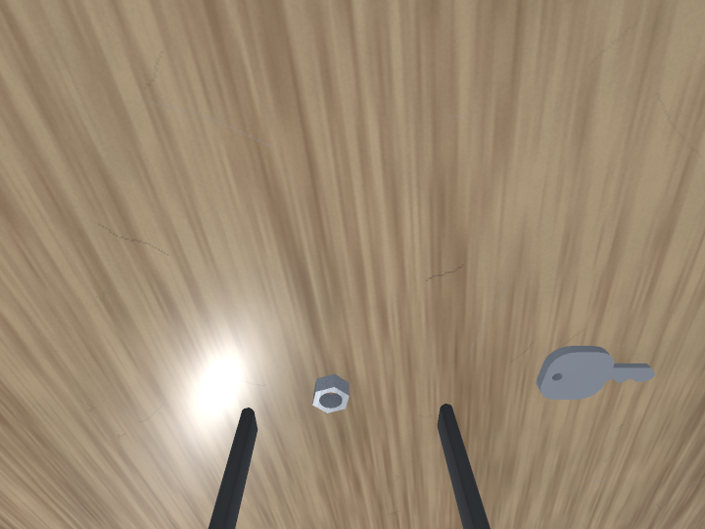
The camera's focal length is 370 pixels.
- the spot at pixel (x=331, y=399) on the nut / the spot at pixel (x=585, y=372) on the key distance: 3.9 inches
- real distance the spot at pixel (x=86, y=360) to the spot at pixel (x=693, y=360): 9.2 inches
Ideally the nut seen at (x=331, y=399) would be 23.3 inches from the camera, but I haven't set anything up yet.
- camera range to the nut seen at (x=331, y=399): 5.8 inches
